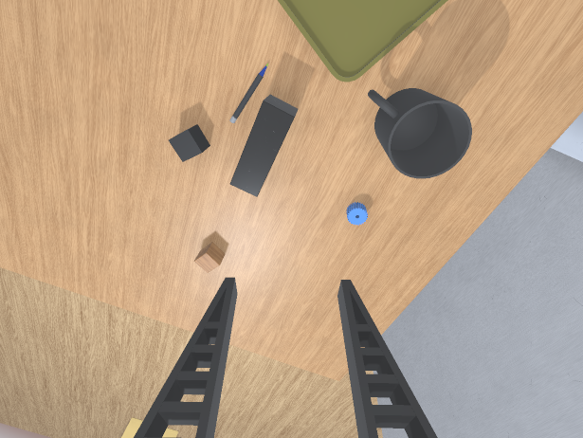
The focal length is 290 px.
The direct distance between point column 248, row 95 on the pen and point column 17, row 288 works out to 250.5 centimetres.
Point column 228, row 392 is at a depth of 238.8 centimetres.
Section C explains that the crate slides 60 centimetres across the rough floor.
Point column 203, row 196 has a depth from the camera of 52.8 centimetres.
